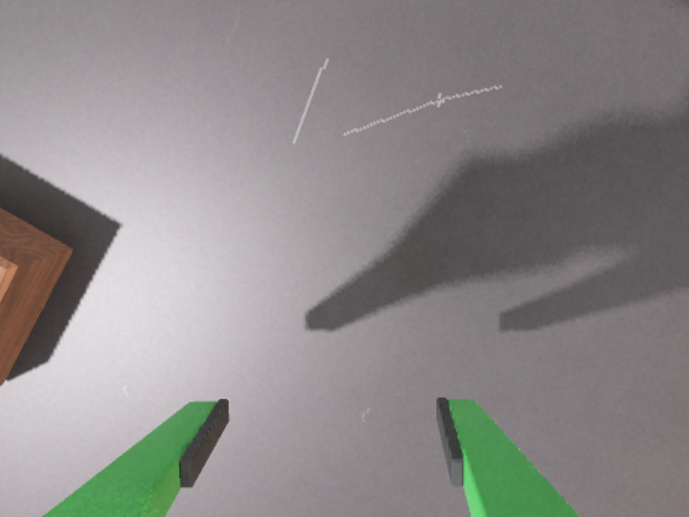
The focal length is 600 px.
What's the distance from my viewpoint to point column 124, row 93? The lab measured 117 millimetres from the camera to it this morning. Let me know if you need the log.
117 millimetres

